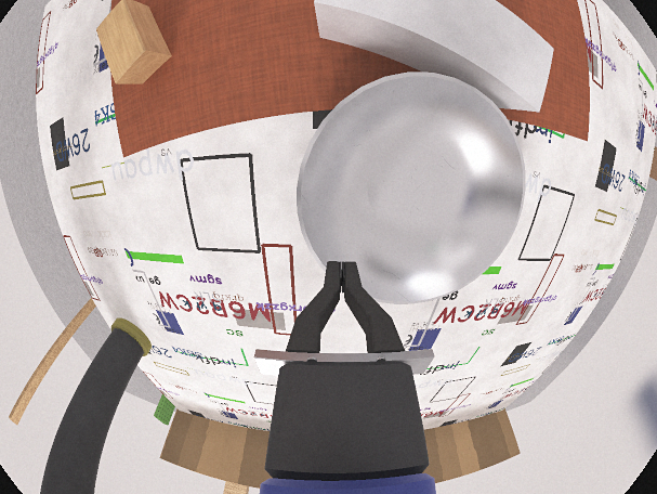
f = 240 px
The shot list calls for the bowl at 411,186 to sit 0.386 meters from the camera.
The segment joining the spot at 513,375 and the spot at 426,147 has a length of 0.577 meters.
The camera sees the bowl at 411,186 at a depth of 0.197 meters.
